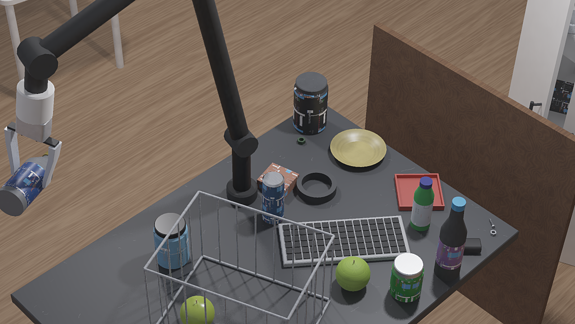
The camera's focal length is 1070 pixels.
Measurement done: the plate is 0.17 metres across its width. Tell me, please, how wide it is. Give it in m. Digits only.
0.17
